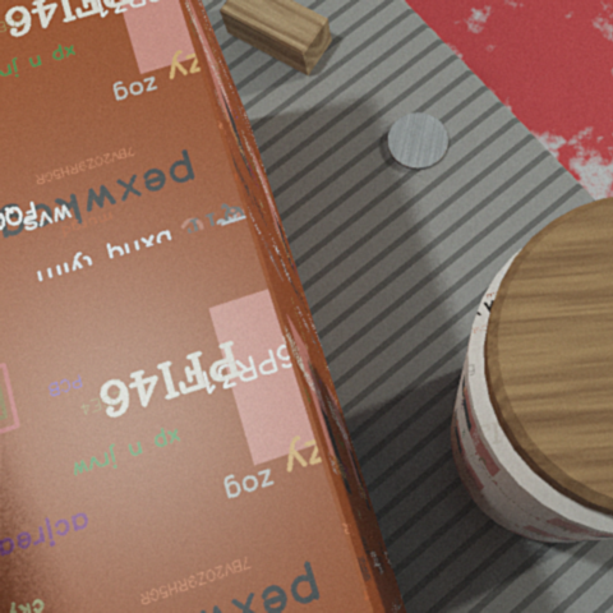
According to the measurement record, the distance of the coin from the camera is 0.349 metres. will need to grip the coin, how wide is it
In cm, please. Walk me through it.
Distance ≈ 34.9 cm, as given
Opposite edges: (388, 141), (447, 141)
Size in pixels = 447 − 388 = 59 px
Focal length ≈ 920 px
Real size = distance × size in pixels / focal length = 34.9 × 59 / 920 = 2.2 cm
